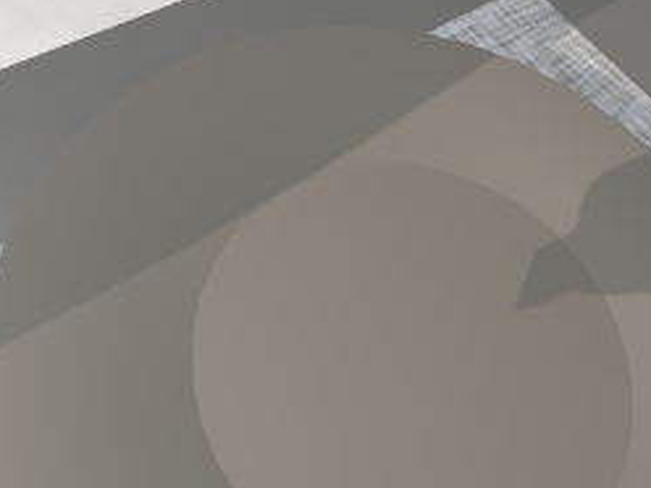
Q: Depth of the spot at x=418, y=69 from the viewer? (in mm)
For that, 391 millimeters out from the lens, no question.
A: 391 millimeters
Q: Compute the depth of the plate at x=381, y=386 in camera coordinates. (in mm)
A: About 318 millimeters
